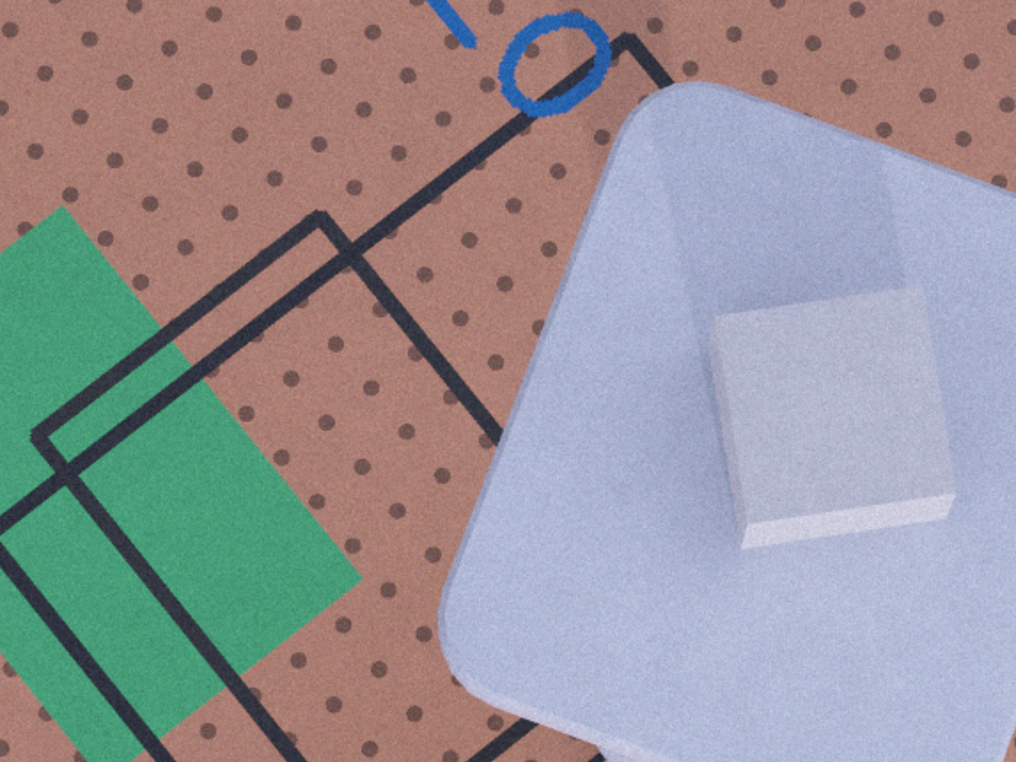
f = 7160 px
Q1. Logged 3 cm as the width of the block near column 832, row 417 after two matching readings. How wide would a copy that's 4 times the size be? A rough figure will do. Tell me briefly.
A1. That comes to 12 cm.

